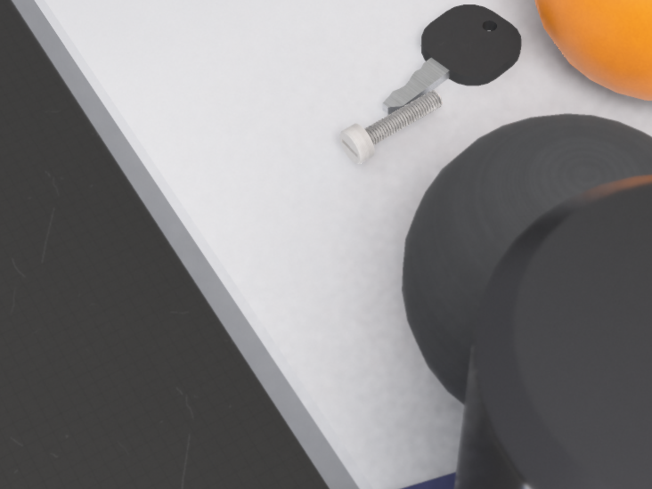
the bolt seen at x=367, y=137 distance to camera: 32.9 centimeters.
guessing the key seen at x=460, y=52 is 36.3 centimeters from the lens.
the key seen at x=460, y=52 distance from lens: 35.2 centimeters.
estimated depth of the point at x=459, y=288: 24.9 centimeters.
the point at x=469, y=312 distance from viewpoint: 24.8 centimeters.
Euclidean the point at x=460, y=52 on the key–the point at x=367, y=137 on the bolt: 4.2 centimeters.
